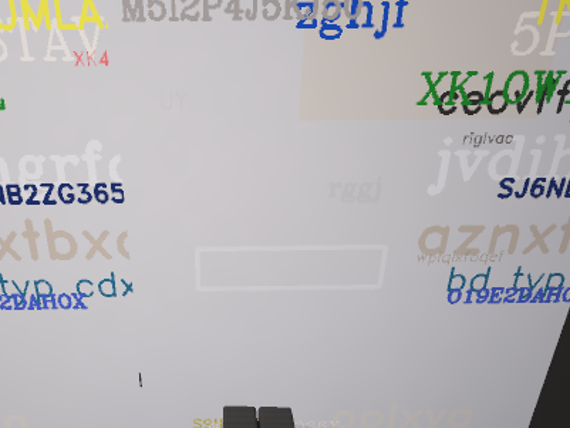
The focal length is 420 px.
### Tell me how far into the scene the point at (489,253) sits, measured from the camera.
149 millimetres

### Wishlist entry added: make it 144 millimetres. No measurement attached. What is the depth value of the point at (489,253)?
149 millimetres

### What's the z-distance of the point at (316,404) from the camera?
154 millimetres

